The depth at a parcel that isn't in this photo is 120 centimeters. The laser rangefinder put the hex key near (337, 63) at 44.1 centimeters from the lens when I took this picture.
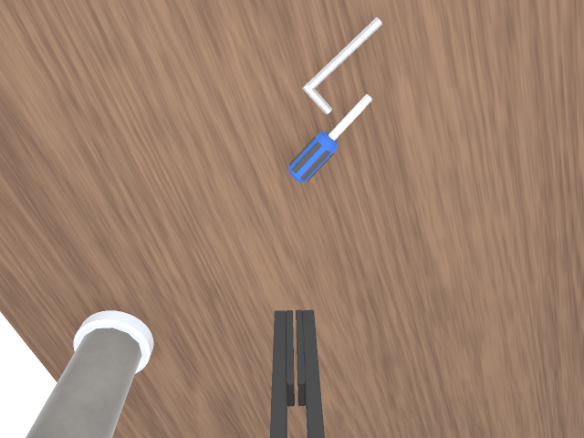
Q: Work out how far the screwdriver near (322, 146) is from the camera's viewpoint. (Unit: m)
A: 0.46
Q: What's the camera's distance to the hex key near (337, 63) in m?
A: 0.441
